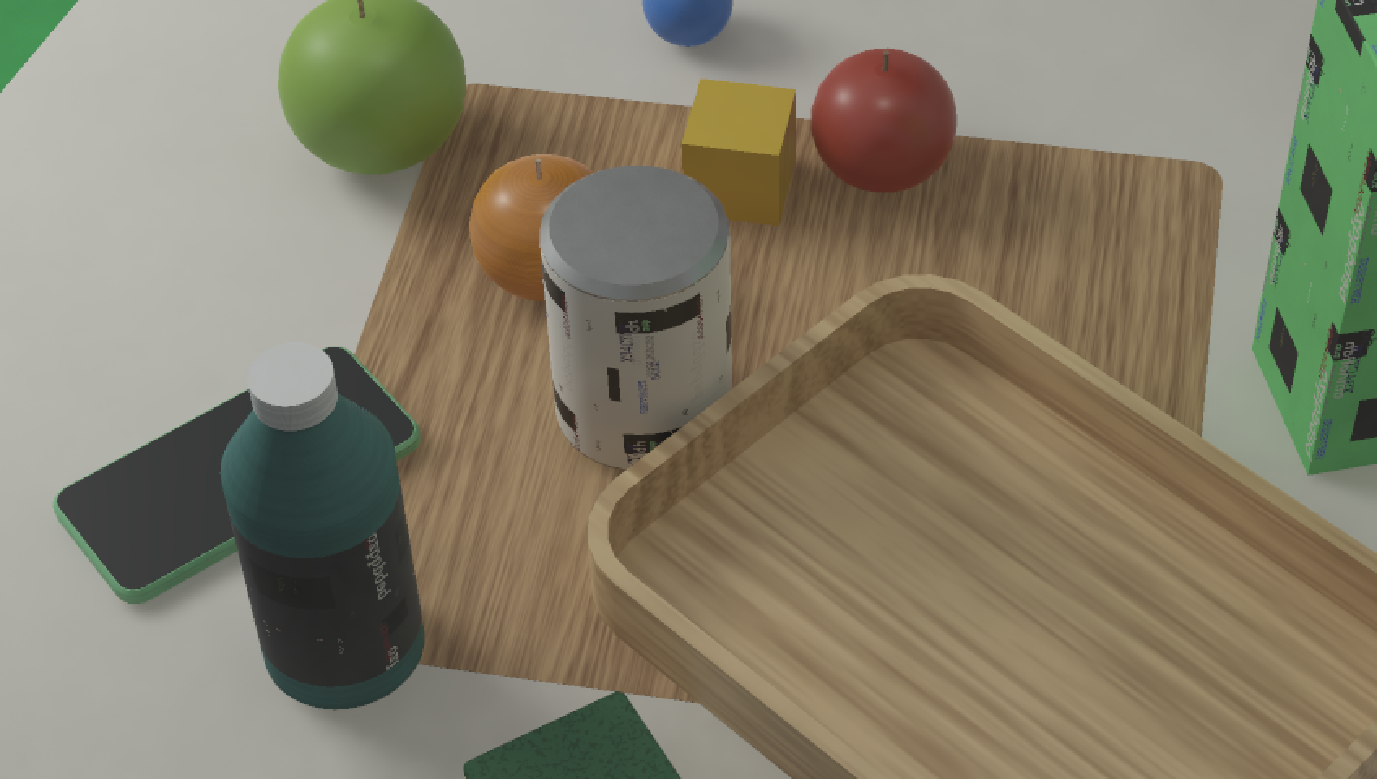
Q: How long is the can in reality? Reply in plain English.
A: The overall length of the can works out to 4.5 inches.
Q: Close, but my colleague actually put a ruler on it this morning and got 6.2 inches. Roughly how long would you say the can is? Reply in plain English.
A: The longest visible dimension of the can is 6.2 inches.
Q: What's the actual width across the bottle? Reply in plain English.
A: For the bottle, the width is 3.3 inches.
